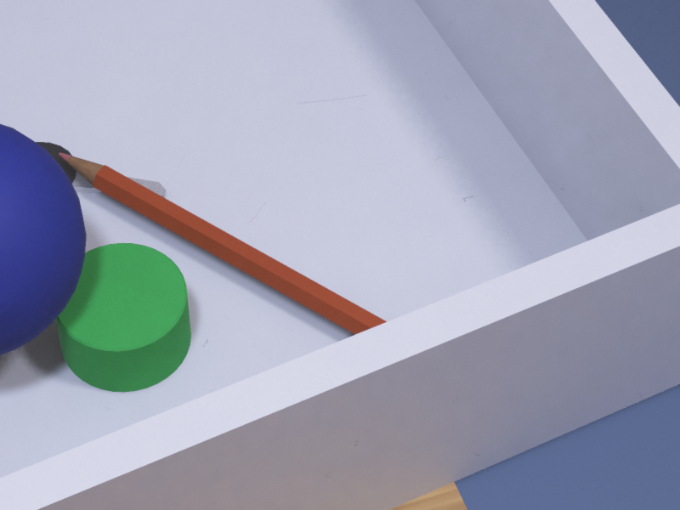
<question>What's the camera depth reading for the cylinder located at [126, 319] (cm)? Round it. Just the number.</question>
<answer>55</answer>
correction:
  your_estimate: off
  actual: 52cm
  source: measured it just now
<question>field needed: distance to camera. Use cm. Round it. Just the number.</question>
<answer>52</answer>
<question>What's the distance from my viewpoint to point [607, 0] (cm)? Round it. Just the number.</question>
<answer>63</answer>
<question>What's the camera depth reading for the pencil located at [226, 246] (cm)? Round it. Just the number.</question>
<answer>55</answer>
